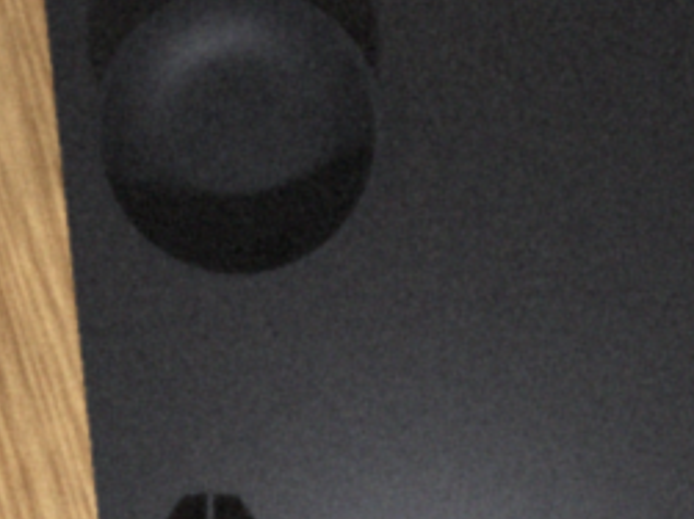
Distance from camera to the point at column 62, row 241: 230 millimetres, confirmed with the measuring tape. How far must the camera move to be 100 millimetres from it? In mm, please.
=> 130
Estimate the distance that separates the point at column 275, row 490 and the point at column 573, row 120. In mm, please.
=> 112
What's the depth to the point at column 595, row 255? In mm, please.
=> 224
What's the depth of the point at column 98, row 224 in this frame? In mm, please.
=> 229
